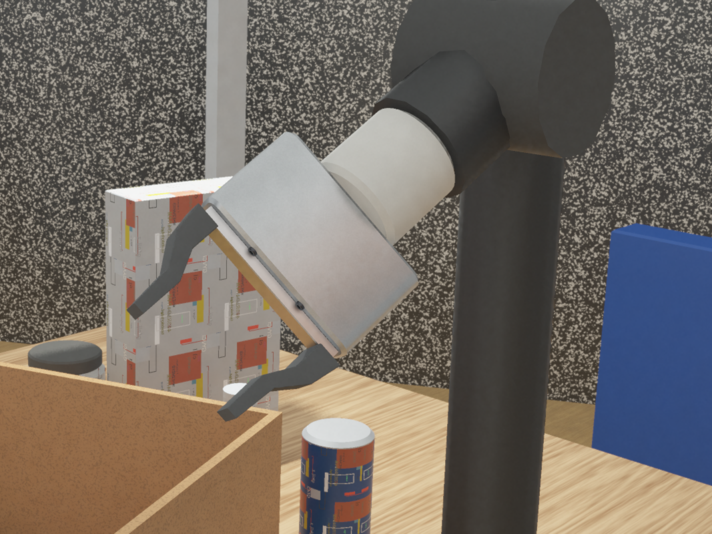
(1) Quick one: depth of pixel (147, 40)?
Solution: 407.5 centimeters from the camera.
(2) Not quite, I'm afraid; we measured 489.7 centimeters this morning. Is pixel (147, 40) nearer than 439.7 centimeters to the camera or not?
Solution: no
